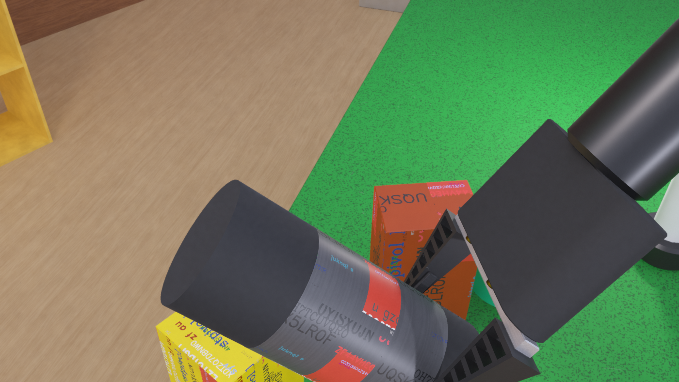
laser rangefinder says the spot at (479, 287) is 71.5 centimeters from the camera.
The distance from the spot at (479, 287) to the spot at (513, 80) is 51.1 centimeters.
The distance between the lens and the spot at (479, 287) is 71.5 centimeters.
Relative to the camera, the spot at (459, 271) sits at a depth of 60.5 centimeters.
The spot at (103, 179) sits 201.5 centimeters from the camera.
